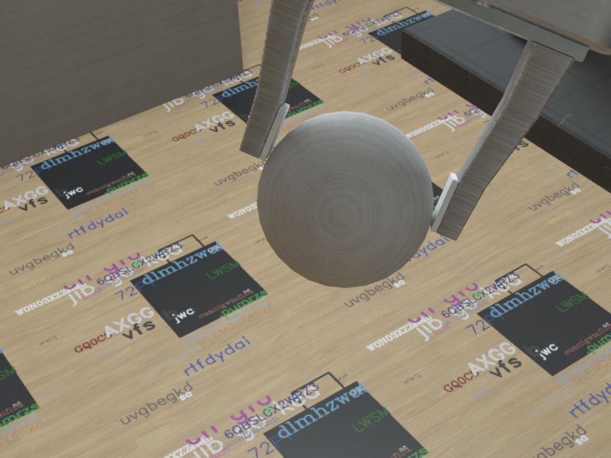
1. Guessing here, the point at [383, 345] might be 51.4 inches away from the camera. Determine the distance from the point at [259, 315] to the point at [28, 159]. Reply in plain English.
In the real scene, the point at [259, 315] and the point at [28, 159] are separated by 24.5 inches, point to point.
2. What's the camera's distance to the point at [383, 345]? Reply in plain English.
The point at [383, 345] sits 63.9 inches from the camera.
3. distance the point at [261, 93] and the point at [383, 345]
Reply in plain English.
The direct distance between the point at [261, 93] and the point at [383, 345] works out to 49.4 inches.
